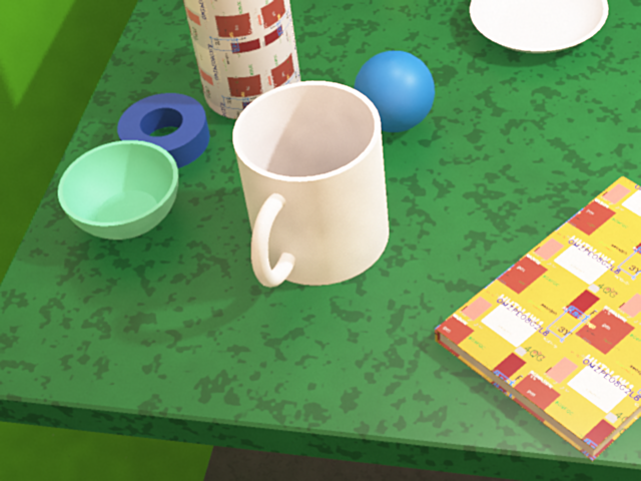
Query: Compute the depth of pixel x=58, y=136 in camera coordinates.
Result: around 113.6cm
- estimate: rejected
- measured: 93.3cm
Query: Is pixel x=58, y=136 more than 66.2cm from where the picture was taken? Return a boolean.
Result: true
